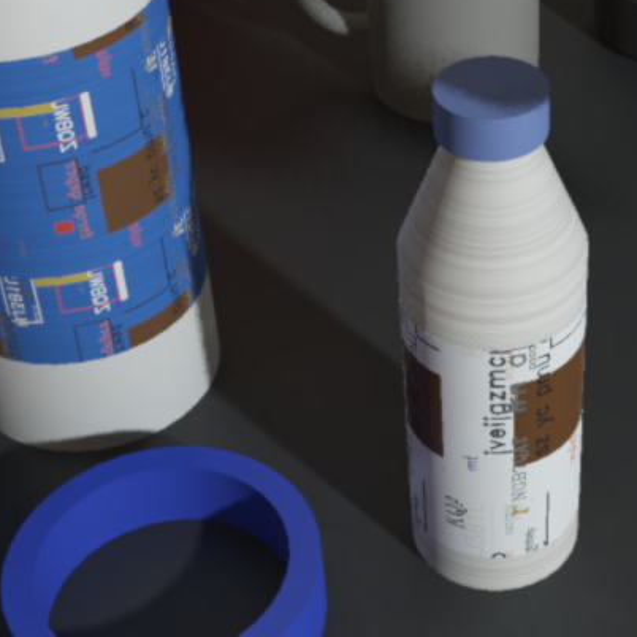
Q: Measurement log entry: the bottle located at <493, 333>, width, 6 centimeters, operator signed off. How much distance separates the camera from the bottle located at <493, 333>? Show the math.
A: Actual size ≈ 6.0 cm, as given
Opposite edges: (401, 322), (583, 322)
Apparent size = 583 − 401 = 182 px
Focal length ≈ 1630 px
Depth = focal length × actual size / apparent size = 1630 × 6.0 / 182 = 53.7 cm
